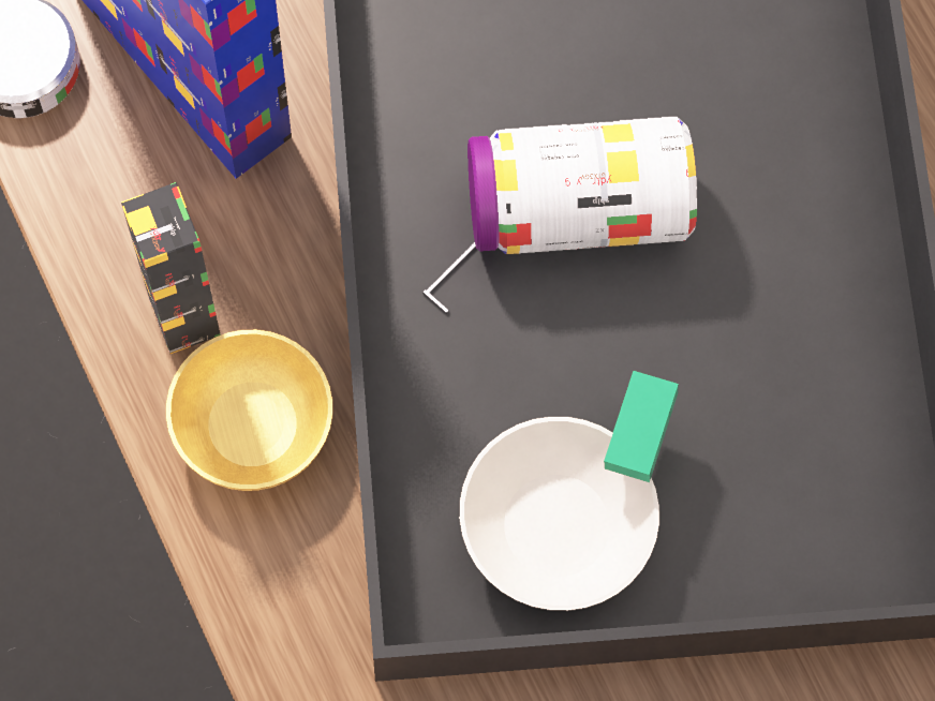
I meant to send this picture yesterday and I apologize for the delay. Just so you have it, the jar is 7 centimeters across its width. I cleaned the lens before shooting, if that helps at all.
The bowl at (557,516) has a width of 11 centimeters.
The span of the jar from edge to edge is 7 centimeters.
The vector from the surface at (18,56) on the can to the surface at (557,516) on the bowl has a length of 42 centimeters.
